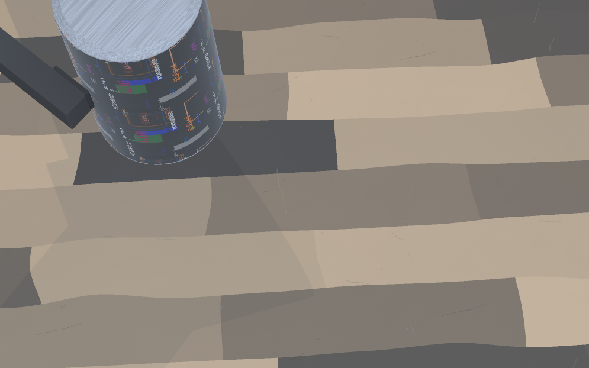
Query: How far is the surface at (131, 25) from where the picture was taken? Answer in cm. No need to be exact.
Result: 68 cm, roughly.
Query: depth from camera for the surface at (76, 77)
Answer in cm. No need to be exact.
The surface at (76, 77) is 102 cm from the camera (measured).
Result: 102 cm.
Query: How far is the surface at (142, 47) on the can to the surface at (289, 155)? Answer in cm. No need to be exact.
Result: I get 30 cm.
